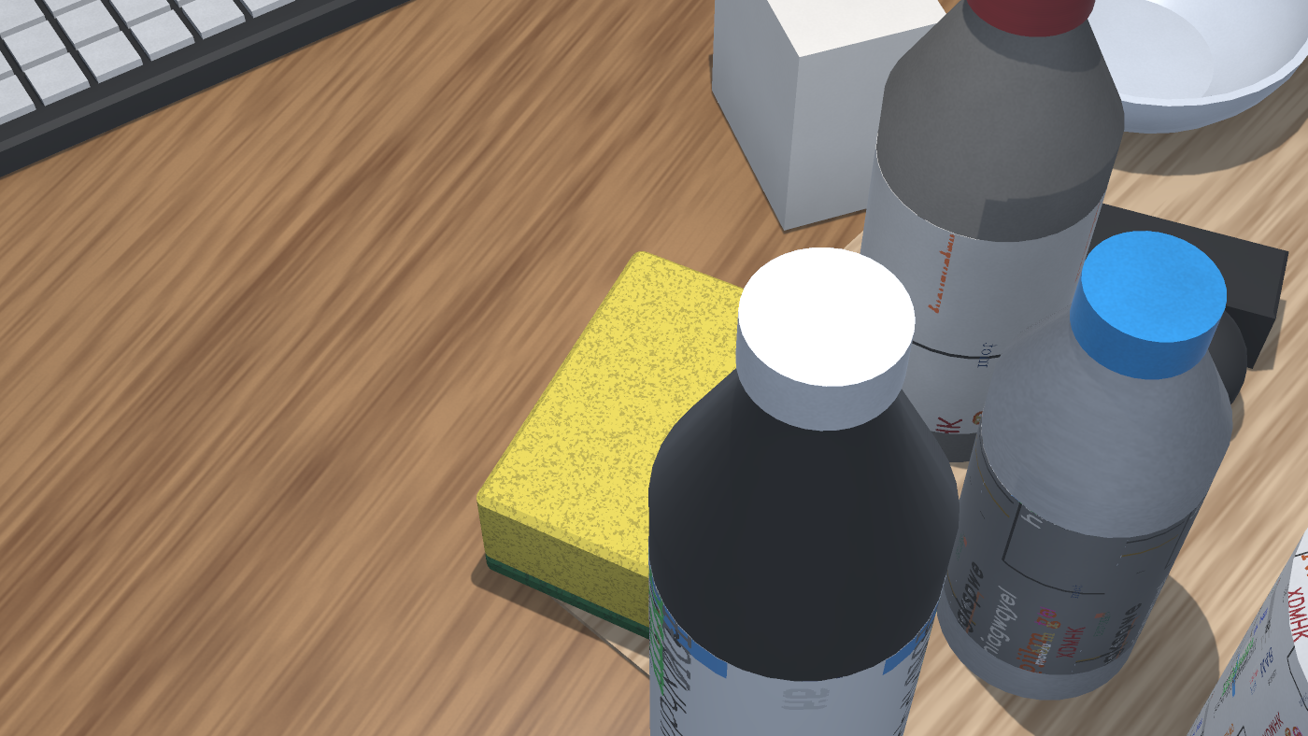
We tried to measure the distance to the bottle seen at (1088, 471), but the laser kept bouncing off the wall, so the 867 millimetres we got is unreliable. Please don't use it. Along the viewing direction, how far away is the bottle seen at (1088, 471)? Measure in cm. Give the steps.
Real size: about 5.3 cm
Edge pixels: (982, 414), (1197, 513)
Size in the image = sqrt((1197 - 982)^2 + (513 - 414)^2) = 237 px
Focal length: about 1740 px
Depth = focal length * real size / size in the image = 1740 * 5.3 / 237 = 38.9 cm
